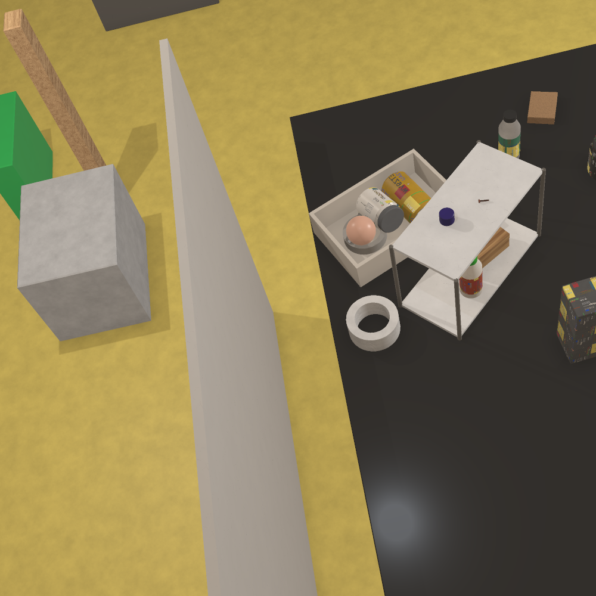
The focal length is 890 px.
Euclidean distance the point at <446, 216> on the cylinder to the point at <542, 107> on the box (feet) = 1.9
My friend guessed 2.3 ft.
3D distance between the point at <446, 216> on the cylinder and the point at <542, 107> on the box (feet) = 1.9
